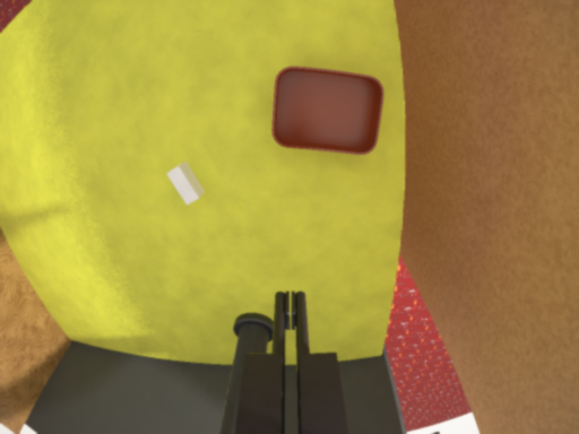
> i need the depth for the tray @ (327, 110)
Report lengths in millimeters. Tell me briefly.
Roughly 325 millimetres from the viewpoint.
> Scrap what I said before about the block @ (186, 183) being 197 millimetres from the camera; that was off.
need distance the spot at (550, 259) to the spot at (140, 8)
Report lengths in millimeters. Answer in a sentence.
I get 686 millimetres.
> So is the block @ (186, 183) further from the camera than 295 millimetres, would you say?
yep
